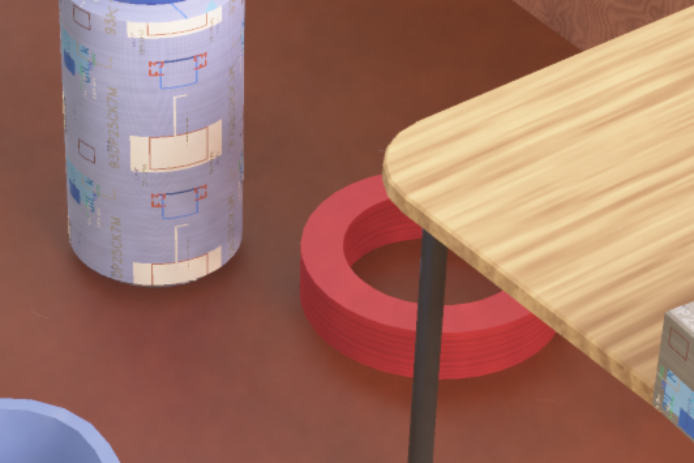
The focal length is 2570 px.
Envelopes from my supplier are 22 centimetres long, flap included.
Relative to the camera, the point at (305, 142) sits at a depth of 115.6 centimetres.
